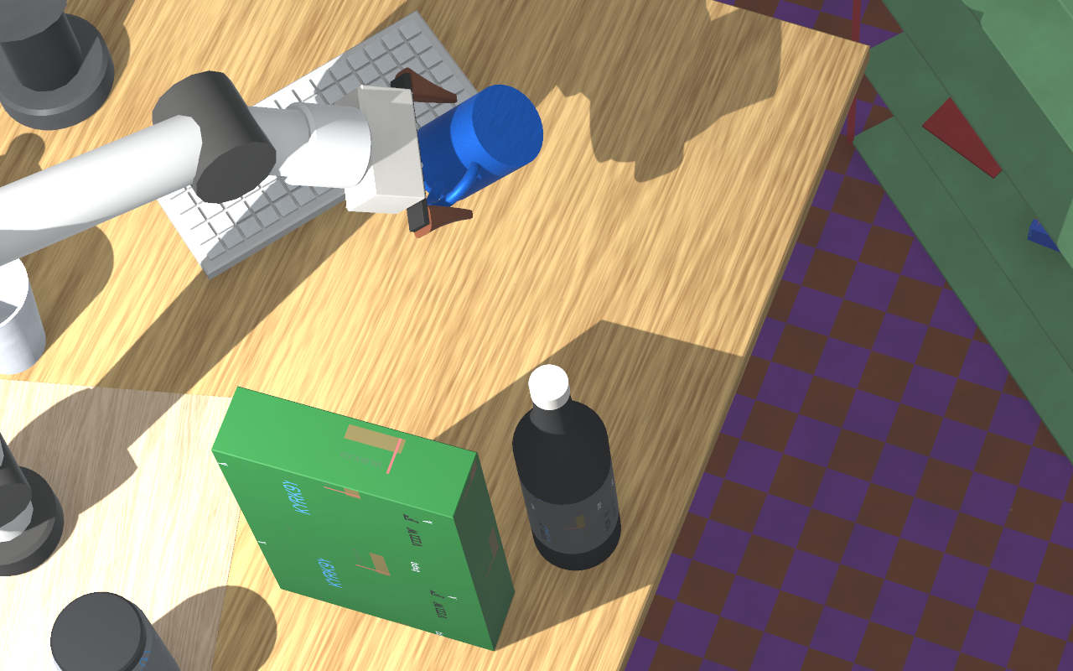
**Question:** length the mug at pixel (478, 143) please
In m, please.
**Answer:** 0.1 m

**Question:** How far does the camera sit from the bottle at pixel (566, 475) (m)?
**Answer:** 2 m

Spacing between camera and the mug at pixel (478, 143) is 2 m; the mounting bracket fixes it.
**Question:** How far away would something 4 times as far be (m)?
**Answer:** 8 m

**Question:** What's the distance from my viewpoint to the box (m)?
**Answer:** 1.9 m

